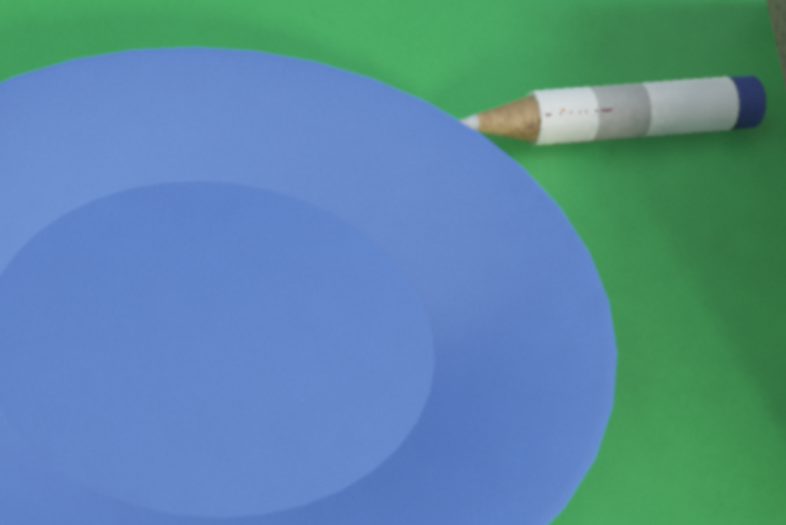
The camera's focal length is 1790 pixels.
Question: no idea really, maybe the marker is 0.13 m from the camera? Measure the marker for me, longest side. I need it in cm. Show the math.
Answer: Depth ≈ 54.7 cm
Edge pixels: (464, 123), (765, 100)
Size in pixels = √((765 - 464)² + (123 - 100)²) = 302 px
True size = depth × size in pixels / focal length = 54.7 × 302 / 1790 = 9.2 cm
